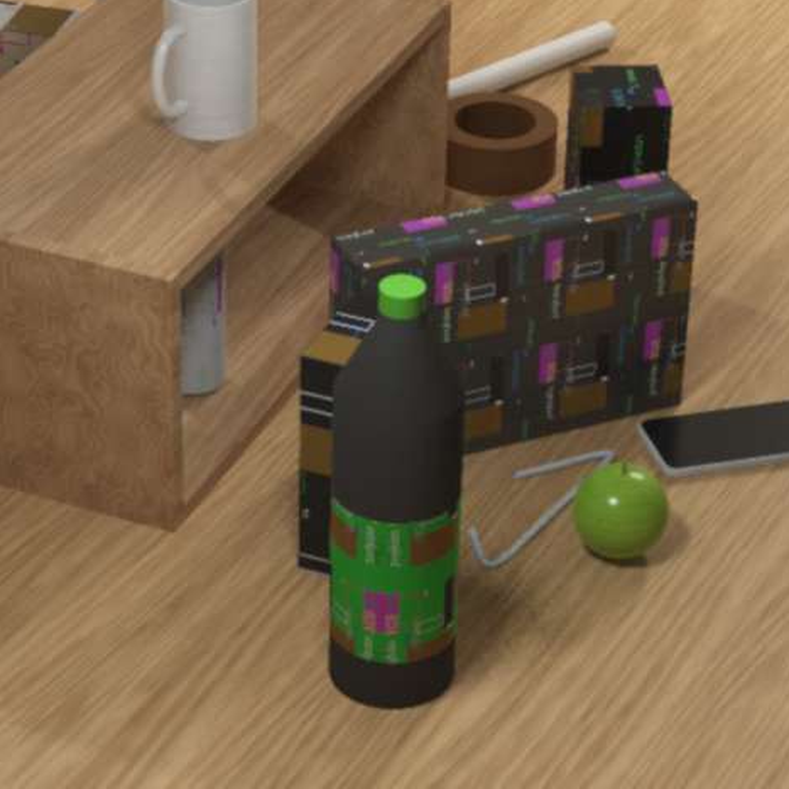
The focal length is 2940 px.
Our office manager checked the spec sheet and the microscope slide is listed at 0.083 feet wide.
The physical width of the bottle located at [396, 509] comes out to 0.3 feet.
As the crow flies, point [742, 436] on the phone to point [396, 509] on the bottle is 1.5 feet.
